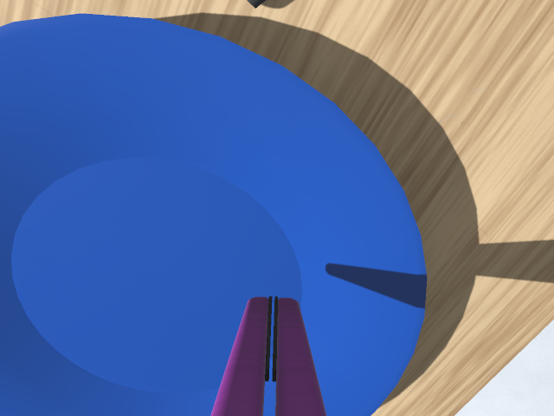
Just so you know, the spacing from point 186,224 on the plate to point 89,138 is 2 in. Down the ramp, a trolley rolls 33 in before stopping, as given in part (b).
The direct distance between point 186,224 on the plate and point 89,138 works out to 2 in.
